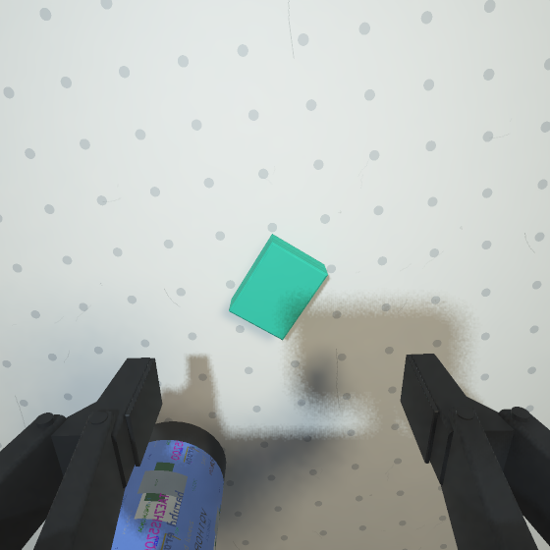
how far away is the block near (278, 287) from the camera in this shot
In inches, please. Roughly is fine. 8 inches
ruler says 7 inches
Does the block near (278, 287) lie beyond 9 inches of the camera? No
